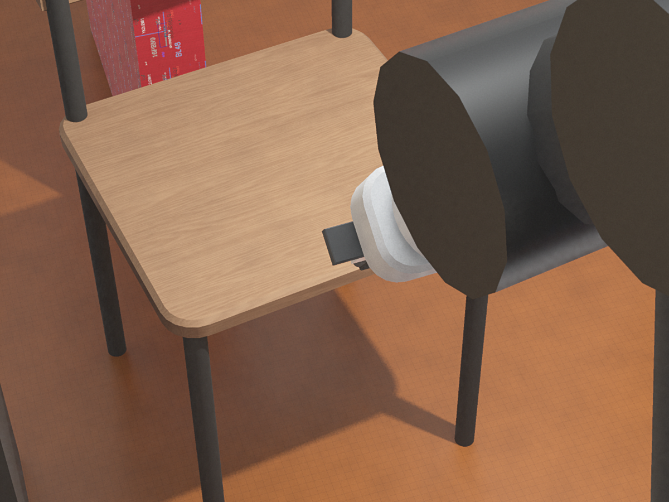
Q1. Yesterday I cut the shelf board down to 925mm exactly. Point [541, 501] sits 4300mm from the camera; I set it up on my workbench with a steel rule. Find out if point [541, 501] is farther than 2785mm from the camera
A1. yes

